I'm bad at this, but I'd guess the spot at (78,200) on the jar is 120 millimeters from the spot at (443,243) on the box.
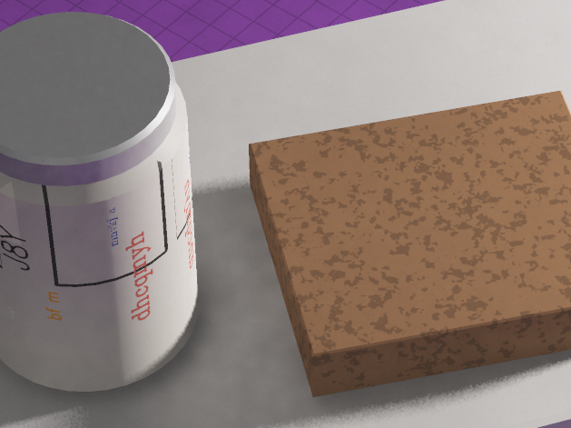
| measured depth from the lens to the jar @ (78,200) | 940 millimeters |
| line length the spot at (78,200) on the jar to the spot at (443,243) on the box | 176 millimeters |
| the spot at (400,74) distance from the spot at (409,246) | 132 millimeters |
